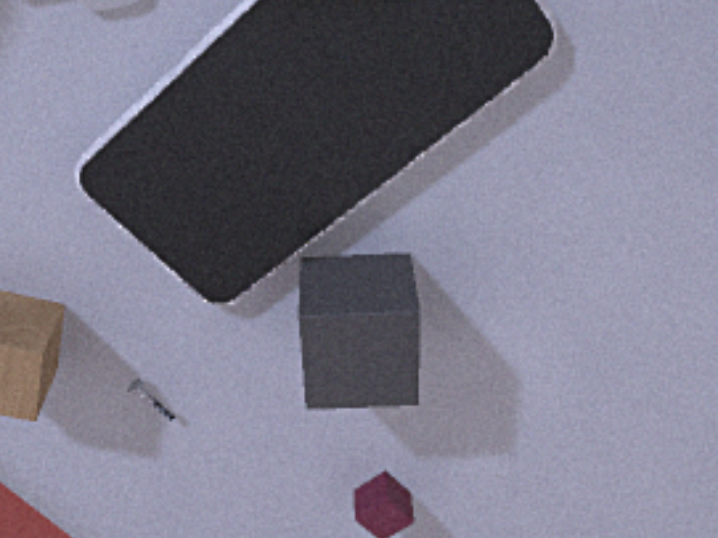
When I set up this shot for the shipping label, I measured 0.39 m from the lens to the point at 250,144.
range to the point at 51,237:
0.421 m
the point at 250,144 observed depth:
0.39 m
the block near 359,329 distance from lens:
0.389 m
